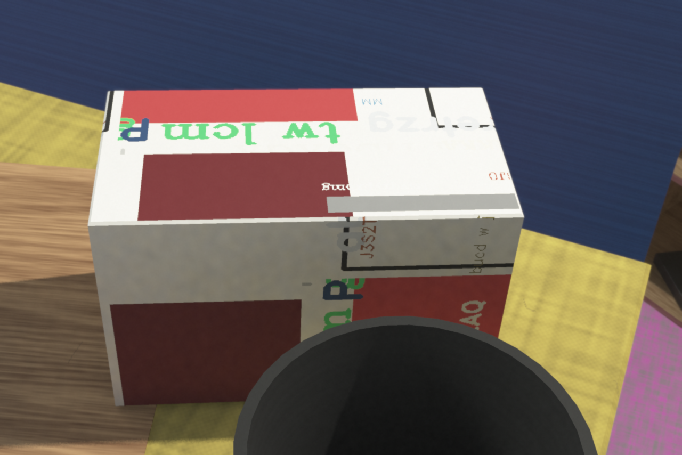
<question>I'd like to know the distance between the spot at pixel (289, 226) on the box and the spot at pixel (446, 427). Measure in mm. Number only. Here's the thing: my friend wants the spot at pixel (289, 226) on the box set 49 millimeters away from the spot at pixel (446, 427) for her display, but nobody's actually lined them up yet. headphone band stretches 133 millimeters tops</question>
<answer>70</answer>
